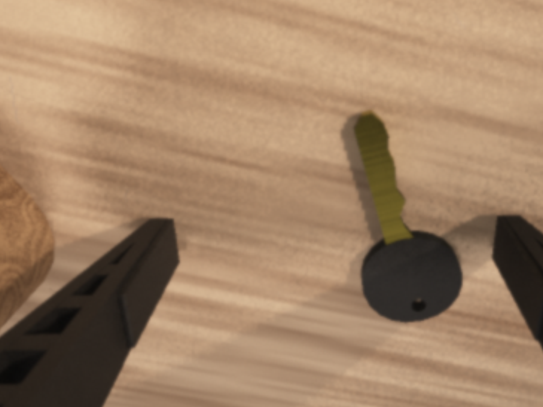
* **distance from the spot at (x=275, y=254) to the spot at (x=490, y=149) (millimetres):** 59
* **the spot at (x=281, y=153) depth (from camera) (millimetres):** 111
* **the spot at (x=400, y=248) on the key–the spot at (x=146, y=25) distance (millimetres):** 77
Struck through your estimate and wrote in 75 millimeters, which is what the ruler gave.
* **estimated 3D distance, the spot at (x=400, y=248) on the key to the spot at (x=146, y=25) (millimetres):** 75
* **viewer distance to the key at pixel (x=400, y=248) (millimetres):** 113
